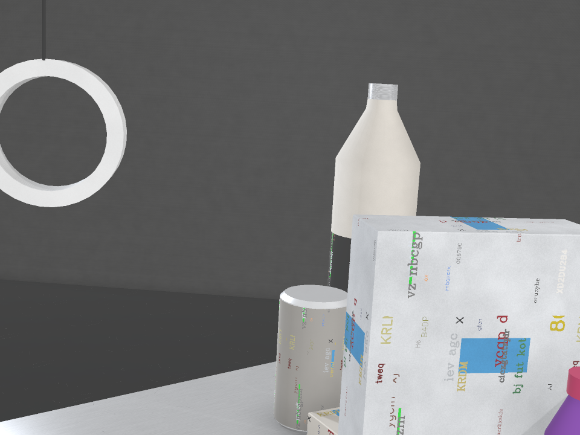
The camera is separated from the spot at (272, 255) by 3.751 m.
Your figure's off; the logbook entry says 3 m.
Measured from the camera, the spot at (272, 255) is 3 m away.
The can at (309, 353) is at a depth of 0.548 m.
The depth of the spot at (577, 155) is 2.856 m.
